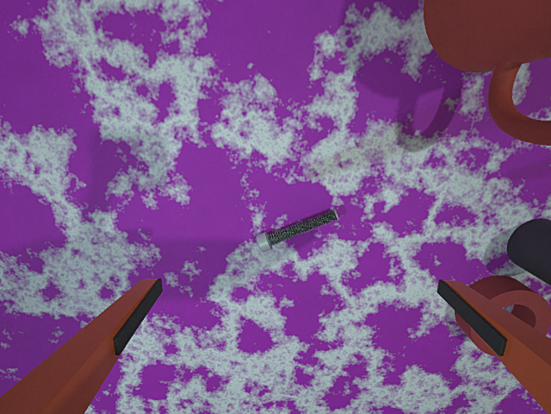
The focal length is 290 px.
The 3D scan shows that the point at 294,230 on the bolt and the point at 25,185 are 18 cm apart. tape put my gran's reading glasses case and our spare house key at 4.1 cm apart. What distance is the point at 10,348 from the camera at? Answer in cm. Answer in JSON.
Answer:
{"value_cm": 23}
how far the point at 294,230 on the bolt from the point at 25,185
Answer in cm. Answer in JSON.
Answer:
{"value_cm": 18}
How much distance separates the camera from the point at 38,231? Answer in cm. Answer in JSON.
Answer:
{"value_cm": 20}
